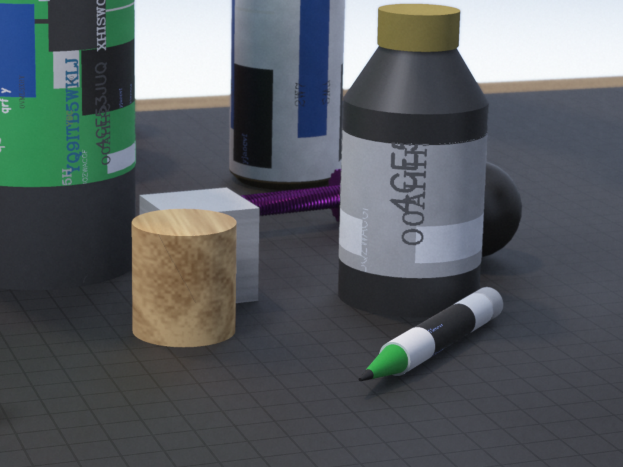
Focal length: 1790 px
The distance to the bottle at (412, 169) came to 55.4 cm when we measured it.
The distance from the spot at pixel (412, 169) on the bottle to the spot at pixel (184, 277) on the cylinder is 8.1 cm.
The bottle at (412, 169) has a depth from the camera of 55.4 cm.
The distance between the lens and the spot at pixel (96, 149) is 58.3 cm.
